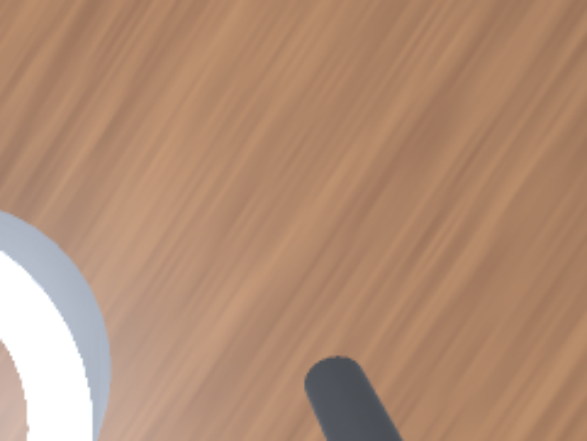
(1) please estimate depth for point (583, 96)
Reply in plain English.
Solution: The z-distance from the camera to point (583, 96) is 235 millimeters.
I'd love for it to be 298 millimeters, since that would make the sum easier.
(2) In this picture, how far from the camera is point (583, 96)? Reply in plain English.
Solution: Point (583, 96) has a depth from the camera of 235 millimeters.
